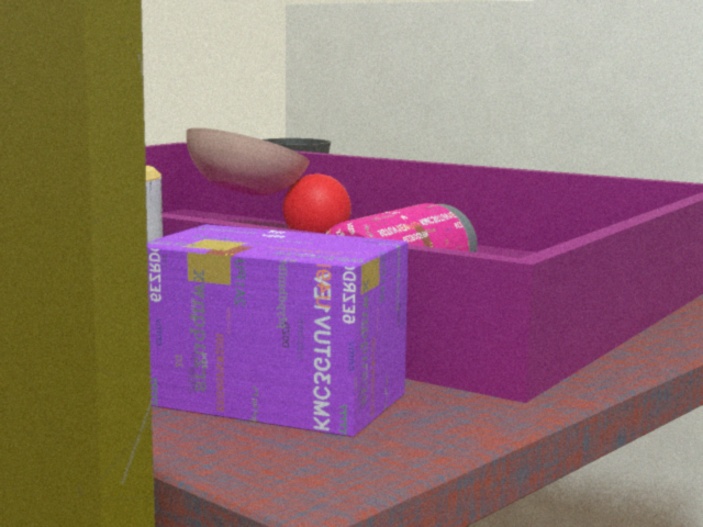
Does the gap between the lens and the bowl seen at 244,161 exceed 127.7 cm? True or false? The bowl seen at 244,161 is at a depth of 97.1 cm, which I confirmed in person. False
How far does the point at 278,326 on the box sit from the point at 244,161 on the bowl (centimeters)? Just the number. 44.8
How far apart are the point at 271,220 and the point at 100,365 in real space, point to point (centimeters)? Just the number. 83.1
